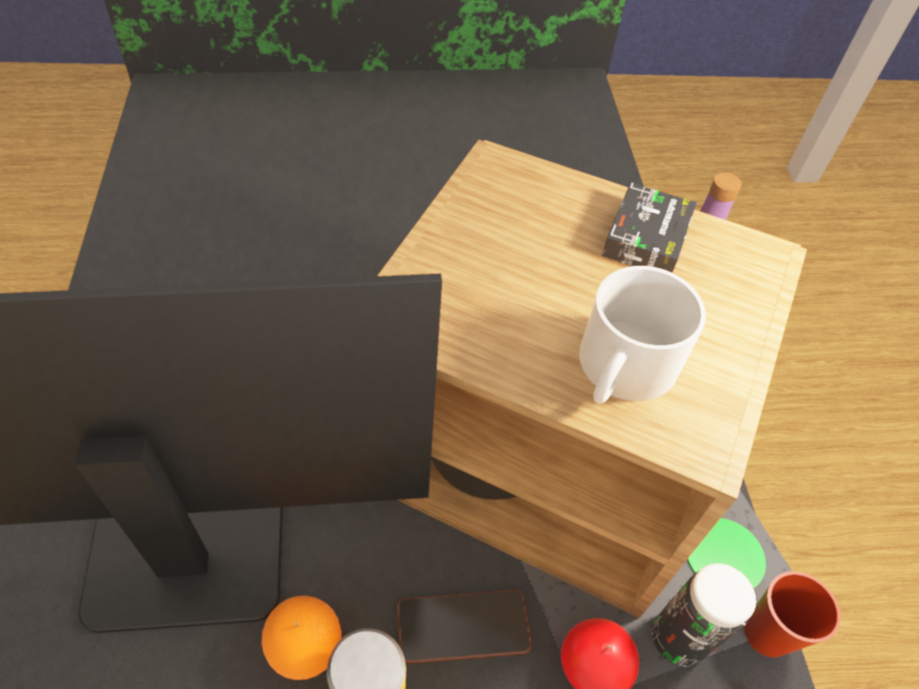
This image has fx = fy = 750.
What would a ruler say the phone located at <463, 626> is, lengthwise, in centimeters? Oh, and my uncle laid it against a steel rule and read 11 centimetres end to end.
11
